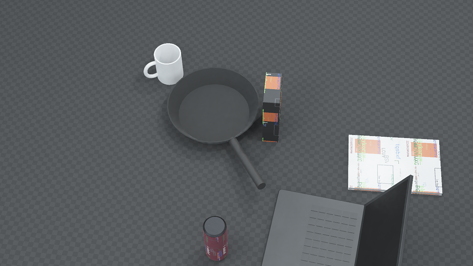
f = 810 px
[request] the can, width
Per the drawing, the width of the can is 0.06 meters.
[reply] 0.06 meters.
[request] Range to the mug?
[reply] 2.5 meters.
